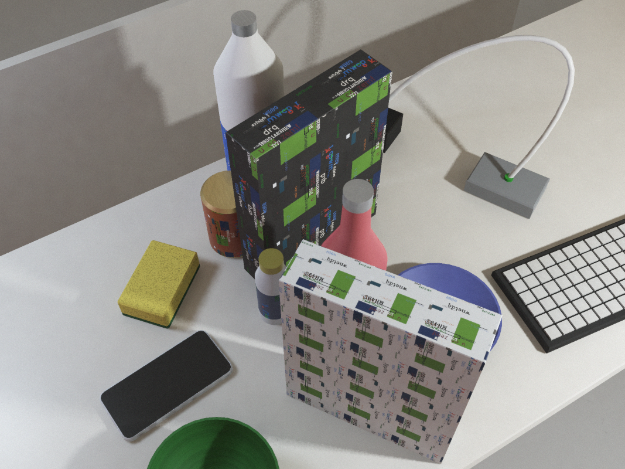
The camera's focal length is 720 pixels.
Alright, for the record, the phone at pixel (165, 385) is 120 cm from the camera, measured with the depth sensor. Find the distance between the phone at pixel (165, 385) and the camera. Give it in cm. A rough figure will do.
120 cm
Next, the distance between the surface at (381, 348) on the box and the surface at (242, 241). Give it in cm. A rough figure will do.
~42 cm
